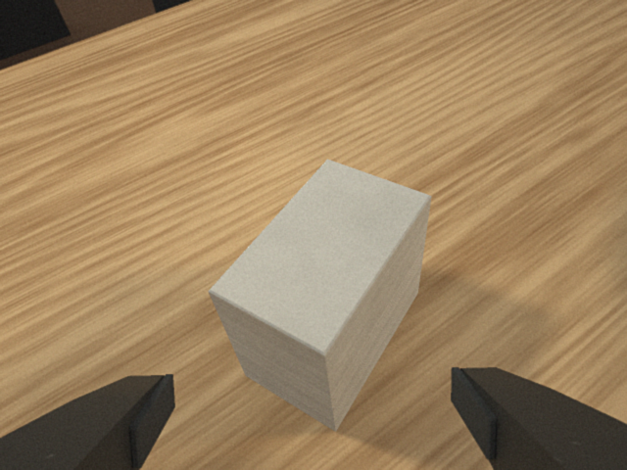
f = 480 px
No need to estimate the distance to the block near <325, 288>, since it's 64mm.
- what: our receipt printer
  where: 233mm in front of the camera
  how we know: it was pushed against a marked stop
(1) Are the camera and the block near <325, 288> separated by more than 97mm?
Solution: no
